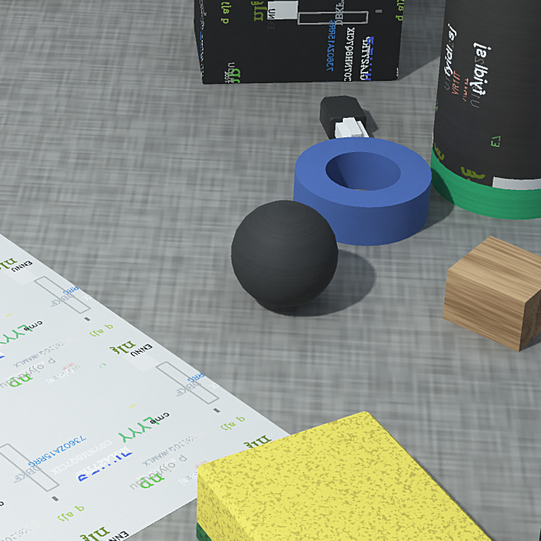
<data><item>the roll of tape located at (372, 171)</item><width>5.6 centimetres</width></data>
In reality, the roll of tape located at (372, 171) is 5.6 centimetres wide.
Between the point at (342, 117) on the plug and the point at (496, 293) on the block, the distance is 16 centimetres.
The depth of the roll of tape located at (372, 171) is 82.4 centimetres.
